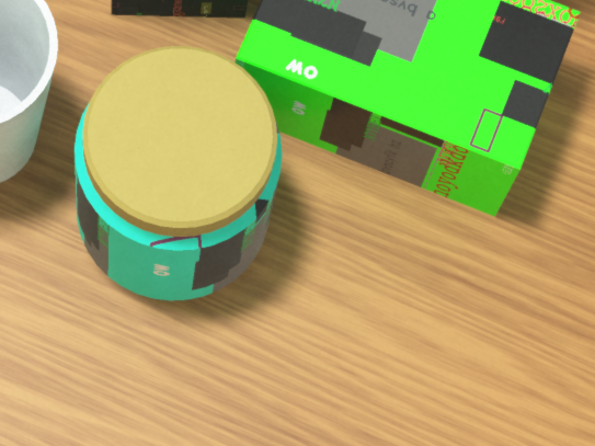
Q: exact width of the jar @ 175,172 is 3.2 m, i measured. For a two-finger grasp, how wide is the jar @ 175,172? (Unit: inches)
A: It looks closer to 3.2 in, so I'd double-check that 3.2 m.
